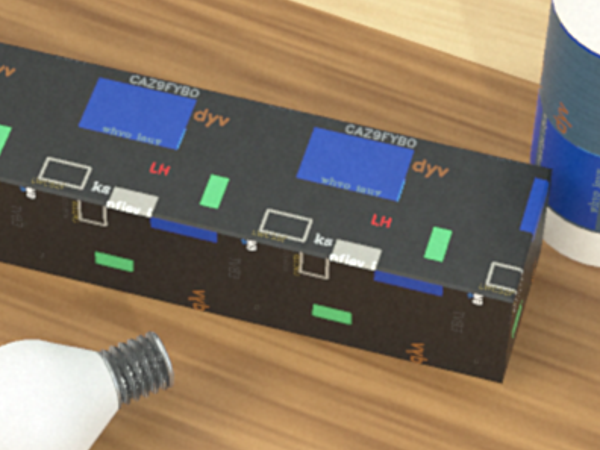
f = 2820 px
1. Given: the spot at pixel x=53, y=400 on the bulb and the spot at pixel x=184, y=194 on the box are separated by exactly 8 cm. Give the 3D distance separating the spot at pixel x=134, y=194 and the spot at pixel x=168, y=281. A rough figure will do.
3 cm
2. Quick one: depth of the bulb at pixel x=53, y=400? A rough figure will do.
81 cm
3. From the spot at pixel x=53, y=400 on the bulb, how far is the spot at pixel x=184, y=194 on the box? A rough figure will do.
8 cm
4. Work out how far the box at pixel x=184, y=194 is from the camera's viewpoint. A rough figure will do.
85 cm
